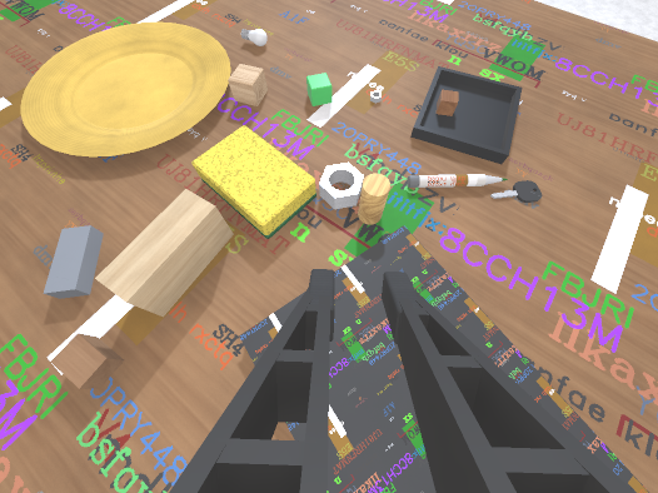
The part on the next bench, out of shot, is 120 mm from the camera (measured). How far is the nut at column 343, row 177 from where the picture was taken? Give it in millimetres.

Approx. 300 millimetres

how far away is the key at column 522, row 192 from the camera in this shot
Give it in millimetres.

Approx. 297 millimetres

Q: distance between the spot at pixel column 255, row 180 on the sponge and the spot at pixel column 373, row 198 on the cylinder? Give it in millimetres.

Approx. 110 millimetres

